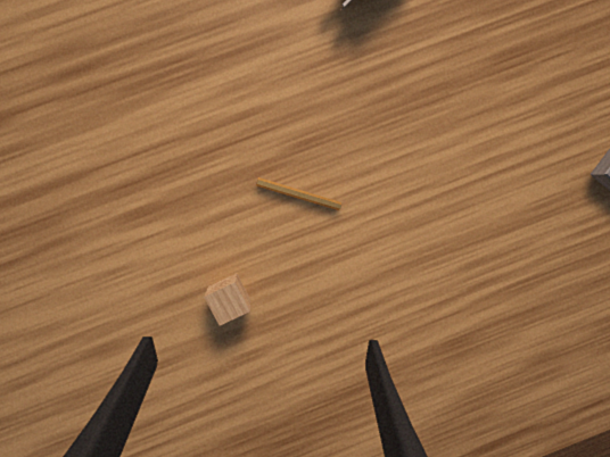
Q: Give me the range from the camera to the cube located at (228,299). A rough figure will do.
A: Approx. 0.22 metres.
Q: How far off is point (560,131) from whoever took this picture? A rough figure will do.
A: Approx. 0.25 metres.
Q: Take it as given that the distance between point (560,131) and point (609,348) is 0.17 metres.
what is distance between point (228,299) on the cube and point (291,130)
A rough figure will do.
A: Approx. 0.11 metres.
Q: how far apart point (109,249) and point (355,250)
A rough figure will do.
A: Approx. 0.16 metres.
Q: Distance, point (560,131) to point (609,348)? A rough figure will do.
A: 0.17 metres.
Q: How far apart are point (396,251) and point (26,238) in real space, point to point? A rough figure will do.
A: Approx. 0.24 metres.
